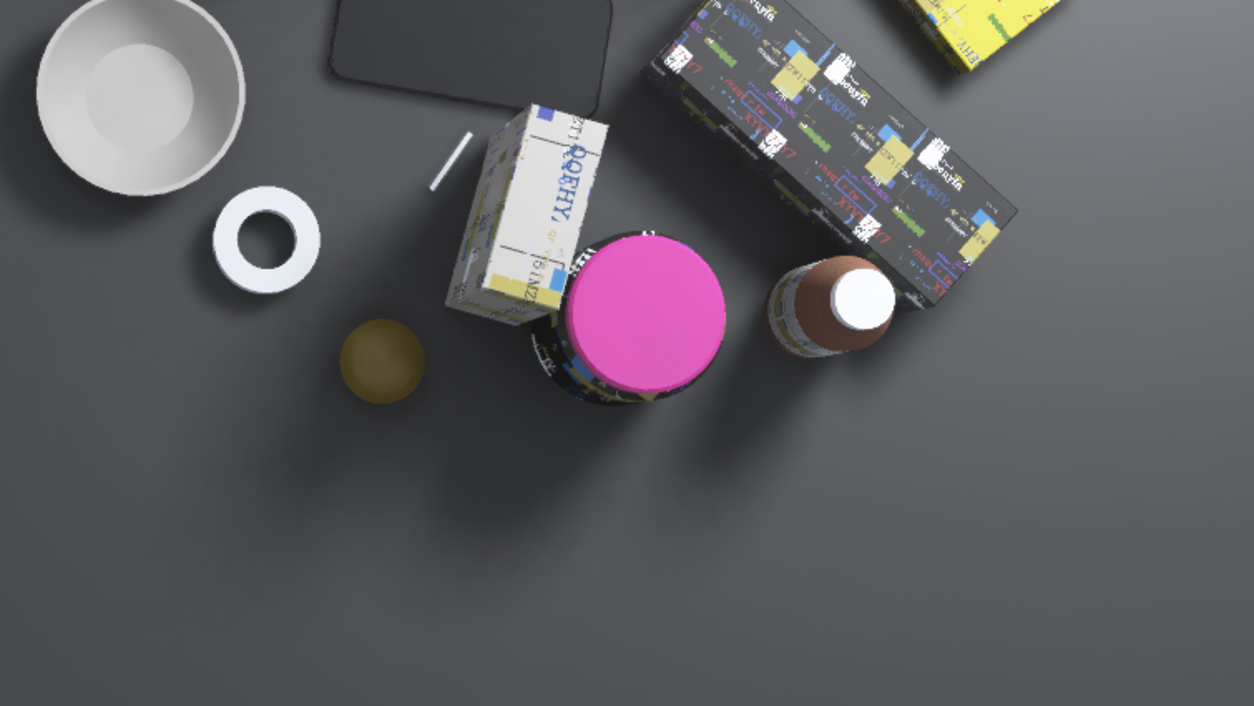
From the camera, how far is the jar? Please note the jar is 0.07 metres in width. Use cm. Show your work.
Real span = 7.0 cm (given)
Endpoints: (567, 280), (707, 369)
Span in pixels = √((707 − 567)² + (369 − 280)²) = 166 px
Focal length ≈ 3870 px
Depth = focal length × real span ÷ span in pixels = 3870 × 7.0 ÷ 166 = 163.2 cm
